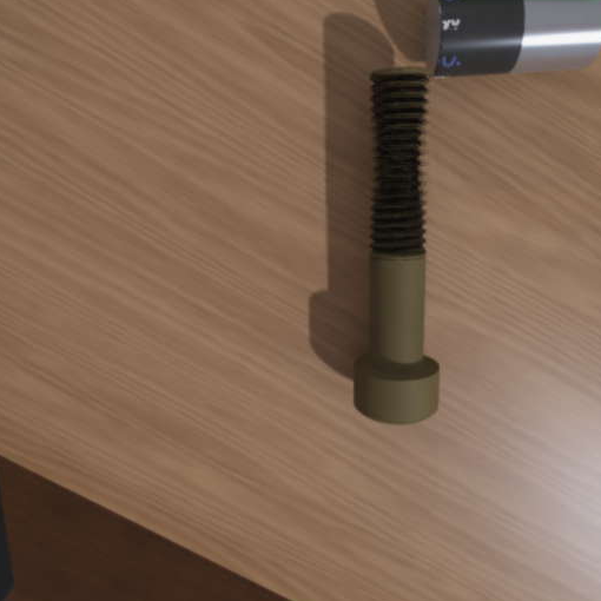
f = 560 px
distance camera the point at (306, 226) approximately 8.1 in
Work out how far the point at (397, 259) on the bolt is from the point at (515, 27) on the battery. approximately 3 in
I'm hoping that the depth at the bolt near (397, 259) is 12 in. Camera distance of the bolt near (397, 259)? approximately 7.2 in
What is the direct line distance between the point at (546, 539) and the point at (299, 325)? approximately 5.6 in
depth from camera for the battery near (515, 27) approximately 6.5 in
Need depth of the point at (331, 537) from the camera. approximately 9.3 in
